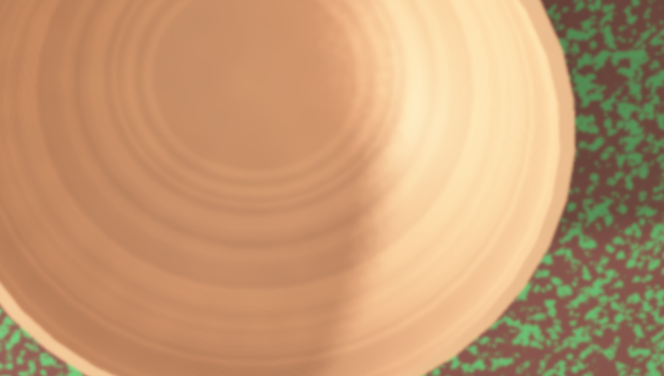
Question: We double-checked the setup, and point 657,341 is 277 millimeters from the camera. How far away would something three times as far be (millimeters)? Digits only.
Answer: 831

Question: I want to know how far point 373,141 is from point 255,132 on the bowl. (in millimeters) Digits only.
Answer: 29

